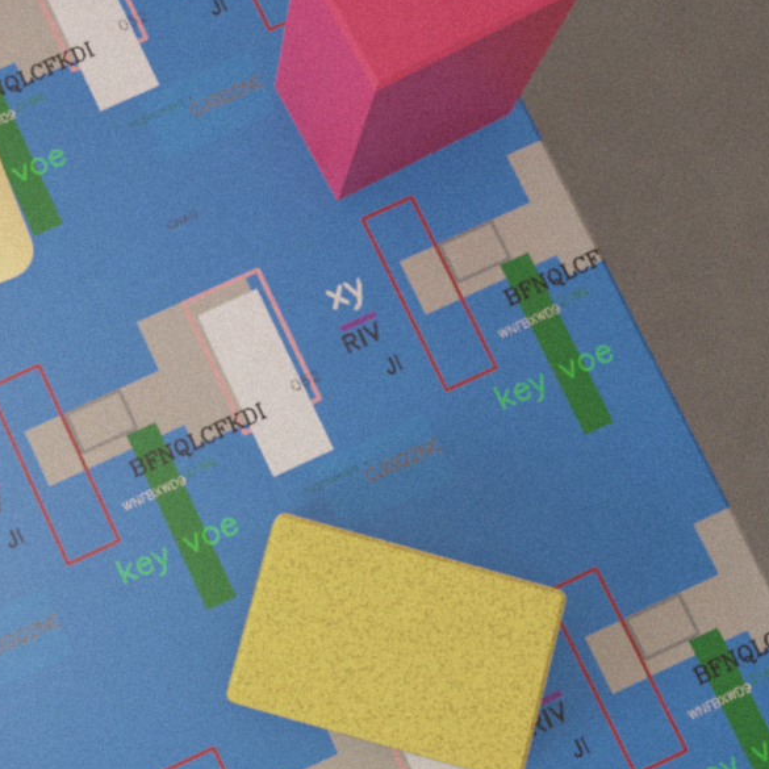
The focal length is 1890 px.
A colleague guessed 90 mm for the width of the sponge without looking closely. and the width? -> The sponge has a width of 72 mm.
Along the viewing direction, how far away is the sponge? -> The sponge has a depth from the camera of 696 mm.
